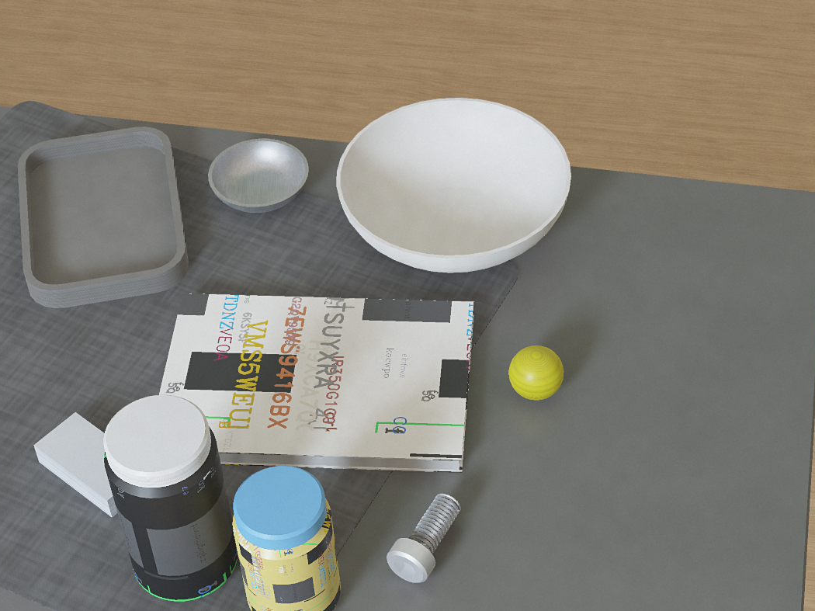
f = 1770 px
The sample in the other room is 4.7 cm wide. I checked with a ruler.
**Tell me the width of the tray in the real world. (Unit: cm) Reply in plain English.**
In reality, the tray is 12.5 centimeters wide.

